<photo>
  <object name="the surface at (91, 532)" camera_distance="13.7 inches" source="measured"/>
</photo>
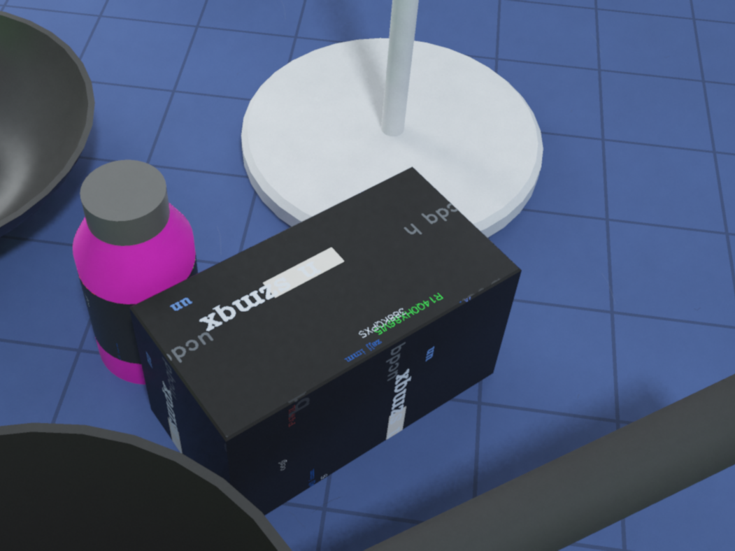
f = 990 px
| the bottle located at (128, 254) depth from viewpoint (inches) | 14.6 |
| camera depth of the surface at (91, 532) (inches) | 13.7 |
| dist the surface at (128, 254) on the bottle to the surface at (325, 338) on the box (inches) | 3.2 |
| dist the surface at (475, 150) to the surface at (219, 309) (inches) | 7.8 |
